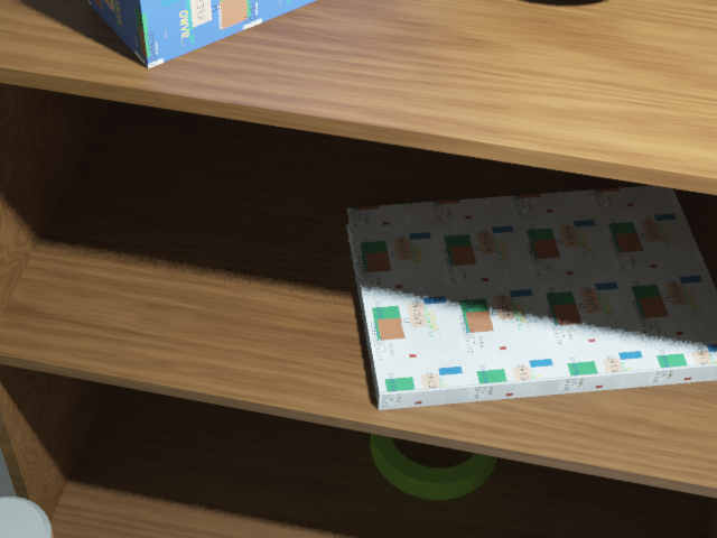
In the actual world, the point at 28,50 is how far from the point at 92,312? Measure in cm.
23.7
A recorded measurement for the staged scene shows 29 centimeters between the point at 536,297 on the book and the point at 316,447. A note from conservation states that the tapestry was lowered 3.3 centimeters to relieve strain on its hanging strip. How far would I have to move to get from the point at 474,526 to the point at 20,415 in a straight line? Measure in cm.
35.3
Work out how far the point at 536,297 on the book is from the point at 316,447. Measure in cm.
29
